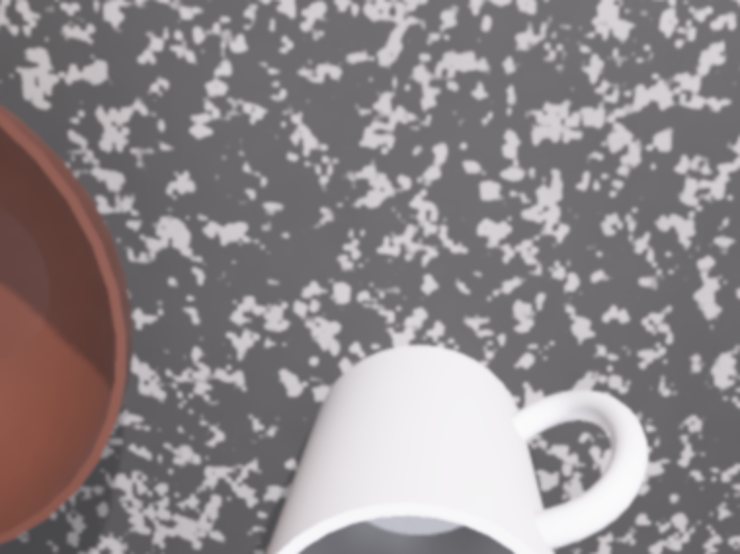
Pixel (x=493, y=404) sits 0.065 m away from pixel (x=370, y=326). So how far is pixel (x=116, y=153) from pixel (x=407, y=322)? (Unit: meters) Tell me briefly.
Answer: It comes to 0.134 metres.
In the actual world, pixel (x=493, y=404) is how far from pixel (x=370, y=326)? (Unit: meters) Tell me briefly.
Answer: Based on your figure, 0.065 metres.
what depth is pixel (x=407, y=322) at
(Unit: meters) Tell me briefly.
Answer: It's 0.31 metres away.
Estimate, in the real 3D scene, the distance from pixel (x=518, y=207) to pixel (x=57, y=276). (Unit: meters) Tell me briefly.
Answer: 0.189 metres
